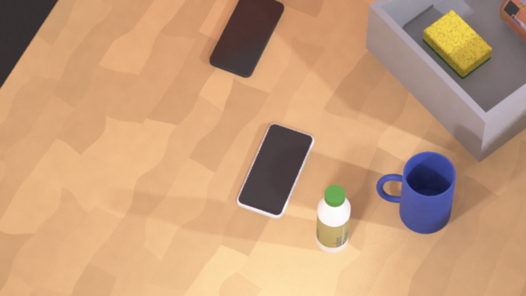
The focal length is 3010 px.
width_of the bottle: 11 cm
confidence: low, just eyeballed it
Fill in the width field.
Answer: 5 cm
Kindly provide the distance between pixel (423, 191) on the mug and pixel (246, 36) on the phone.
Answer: 37 cm
